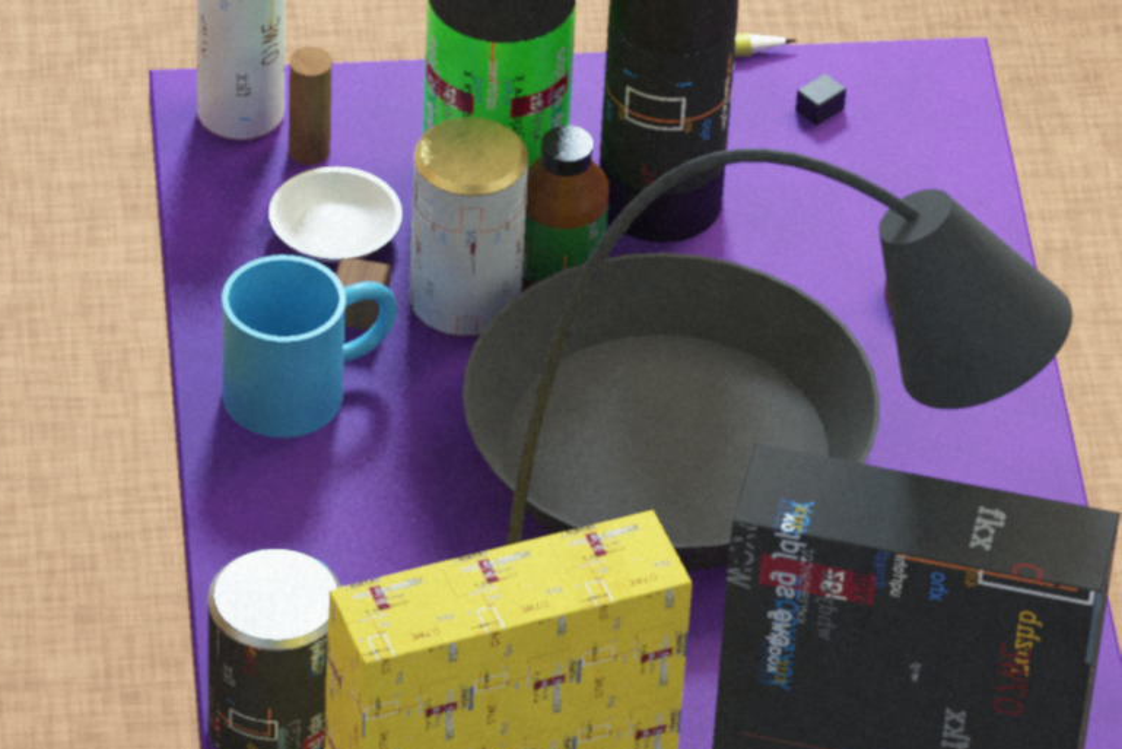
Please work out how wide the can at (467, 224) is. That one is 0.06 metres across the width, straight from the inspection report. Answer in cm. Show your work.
Real size = 6.0 cm (as stated)
No estimate is needed, so the answer is 6.0 cm.
